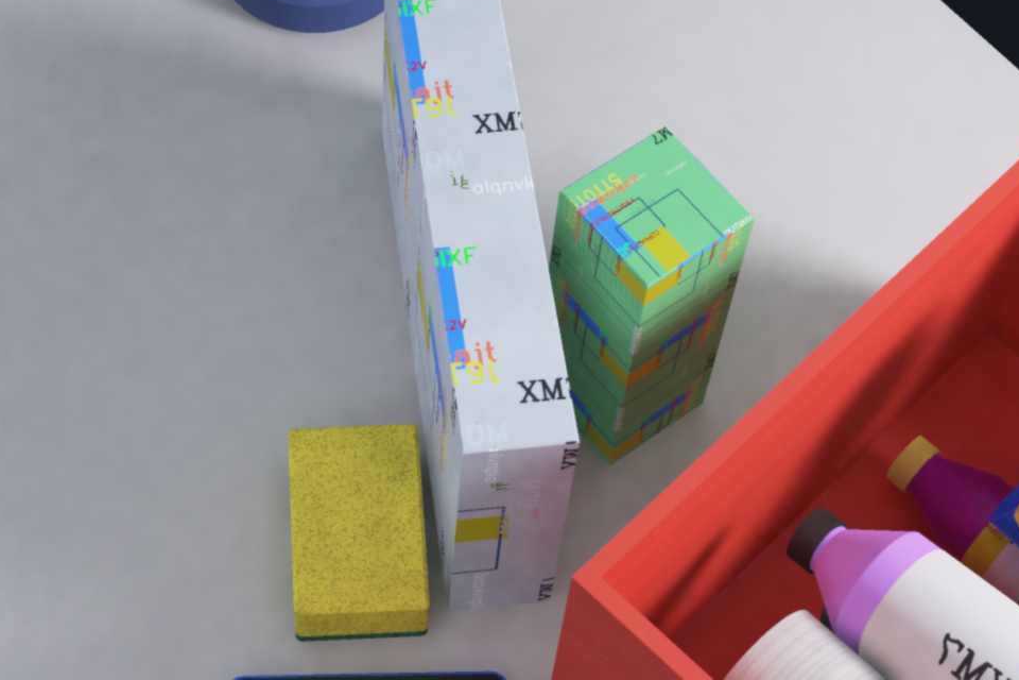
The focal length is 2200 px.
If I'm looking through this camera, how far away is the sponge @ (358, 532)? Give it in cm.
about 117.3 centimetres

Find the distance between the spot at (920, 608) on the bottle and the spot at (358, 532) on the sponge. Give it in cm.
about 30.9 centimetres

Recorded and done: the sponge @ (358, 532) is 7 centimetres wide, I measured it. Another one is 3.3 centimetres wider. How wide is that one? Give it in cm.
10.3 centimetres

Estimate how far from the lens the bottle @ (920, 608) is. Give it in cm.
about 100.2 centimetres

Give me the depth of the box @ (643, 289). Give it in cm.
about 107.6 centimetres

